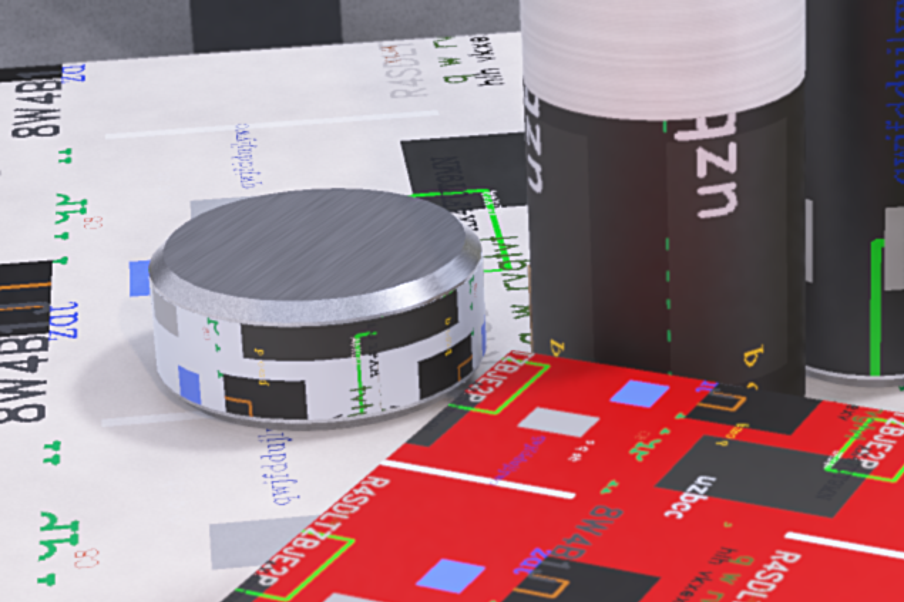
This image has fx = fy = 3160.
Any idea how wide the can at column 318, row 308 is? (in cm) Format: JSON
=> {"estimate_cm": 8.4}
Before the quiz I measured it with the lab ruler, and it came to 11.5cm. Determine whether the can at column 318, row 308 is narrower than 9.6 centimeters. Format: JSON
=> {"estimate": false}
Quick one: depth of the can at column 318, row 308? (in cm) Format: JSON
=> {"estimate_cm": 105.9}
